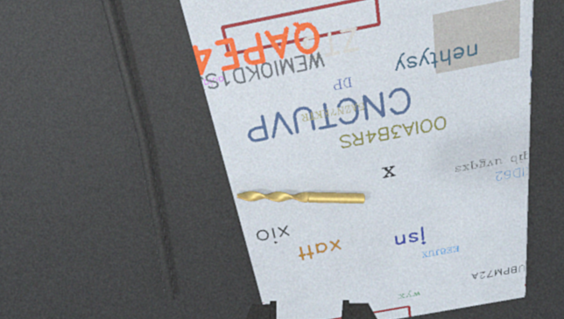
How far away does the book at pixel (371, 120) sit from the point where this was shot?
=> It's roughly 22.7 cm from the lens.
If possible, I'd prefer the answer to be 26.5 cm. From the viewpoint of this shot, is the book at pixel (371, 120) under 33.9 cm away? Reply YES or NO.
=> YES
